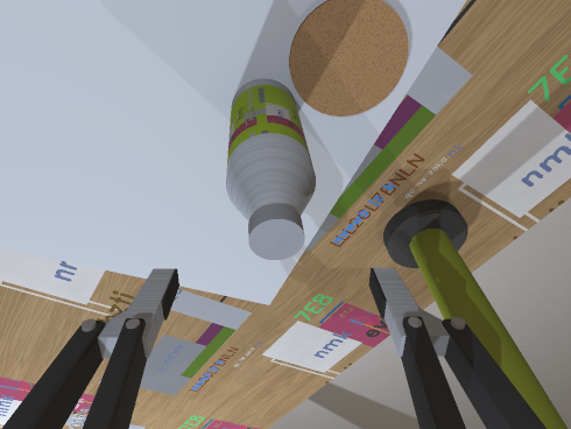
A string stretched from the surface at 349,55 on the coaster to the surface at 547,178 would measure 270 millimeters.
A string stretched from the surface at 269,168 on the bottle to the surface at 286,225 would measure 39 millimeters.
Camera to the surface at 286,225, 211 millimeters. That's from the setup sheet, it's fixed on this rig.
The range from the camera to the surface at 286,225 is 211 millimeters.
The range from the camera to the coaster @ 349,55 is 326 millimeters.
